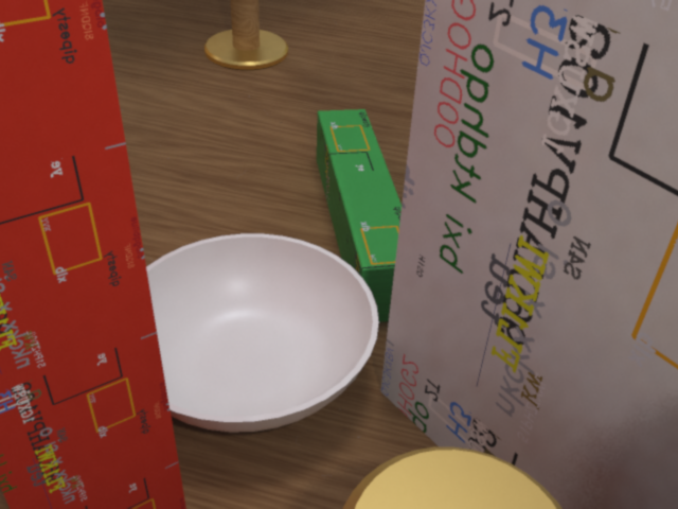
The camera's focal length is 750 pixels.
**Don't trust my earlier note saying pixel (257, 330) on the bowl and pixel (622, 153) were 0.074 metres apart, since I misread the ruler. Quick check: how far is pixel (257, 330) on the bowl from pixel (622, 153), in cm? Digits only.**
25.3

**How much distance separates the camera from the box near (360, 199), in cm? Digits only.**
45.9

